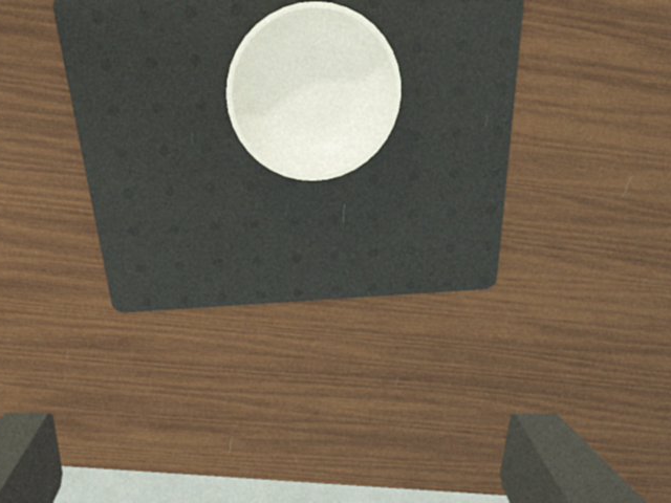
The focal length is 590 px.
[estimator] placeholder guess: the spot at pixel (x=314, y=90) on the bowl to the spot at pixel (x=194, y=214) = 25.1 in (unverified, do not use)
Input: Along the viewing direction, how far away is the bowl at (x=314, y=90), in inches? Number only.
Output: 15.2
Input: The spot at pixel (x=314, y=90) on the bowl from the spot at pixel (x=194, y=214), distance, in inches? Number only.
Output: 4.7
